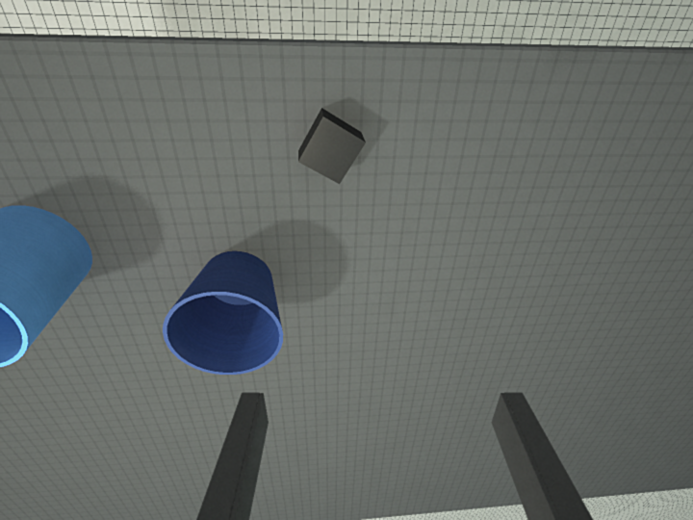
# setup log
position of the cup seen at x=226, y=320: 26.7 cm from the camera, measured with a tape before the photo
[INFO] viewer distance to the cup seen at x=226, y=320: 26.7 cm.
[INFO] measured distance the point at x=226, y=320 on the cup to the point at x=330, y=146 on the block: 14.4 cm.
